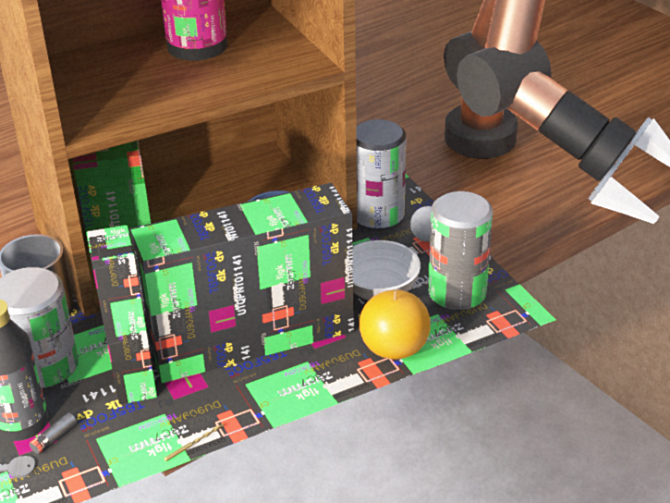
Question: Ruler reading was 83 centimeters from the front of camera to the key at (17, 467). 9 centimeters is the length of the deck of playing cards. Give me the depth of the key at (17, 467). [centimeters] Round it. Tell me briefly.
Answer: 83 centimeters, going by the figure you gave.

